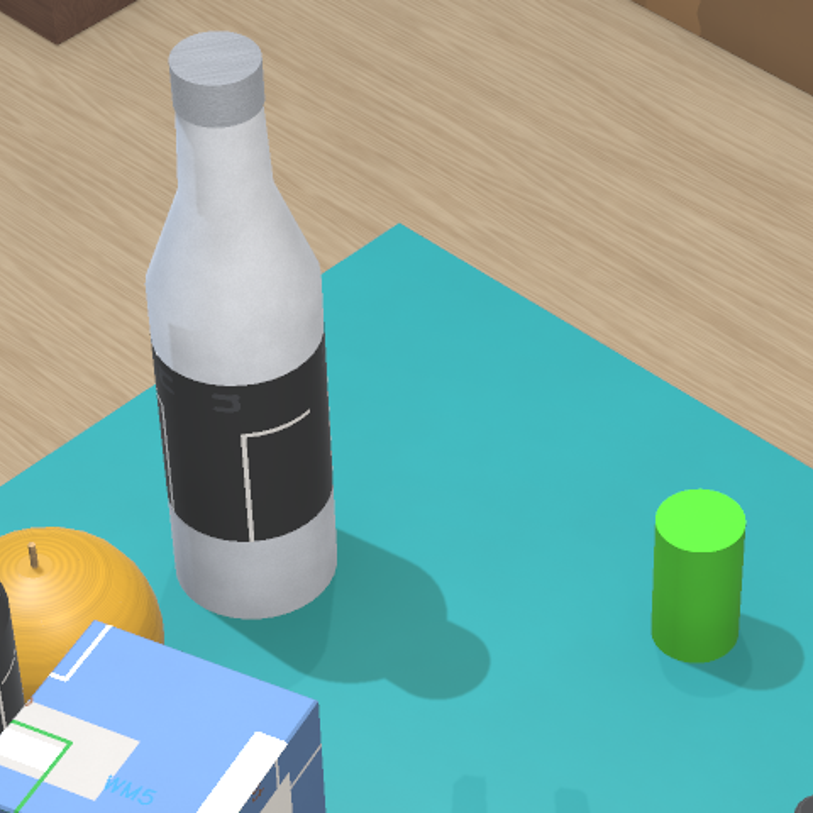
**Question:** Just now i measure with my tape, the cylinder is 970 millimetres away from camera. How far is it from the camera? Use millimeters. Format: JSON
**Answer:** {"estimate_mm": 970}

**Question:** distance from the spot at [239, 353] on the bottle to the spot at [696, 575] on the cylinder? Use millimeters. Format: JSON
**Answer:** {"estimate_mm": 157}

